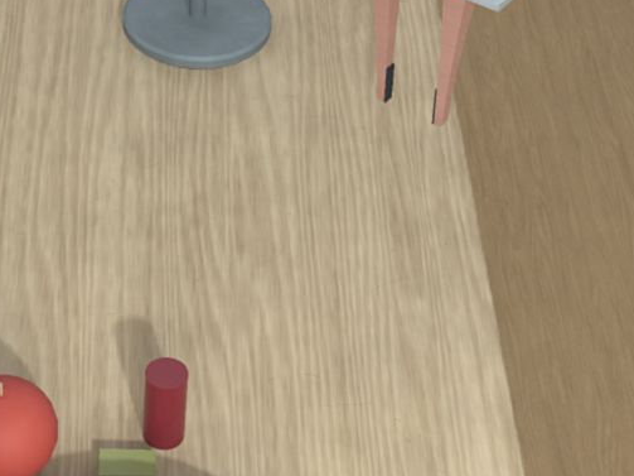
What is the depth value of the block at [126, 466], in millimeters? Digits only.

1318

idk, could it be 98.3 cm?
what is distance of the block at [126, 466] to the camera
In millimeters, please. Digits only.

1318

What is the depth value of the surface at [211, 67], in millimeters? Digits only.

1683

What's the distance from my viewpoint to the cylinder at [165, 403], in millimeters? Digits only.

1318

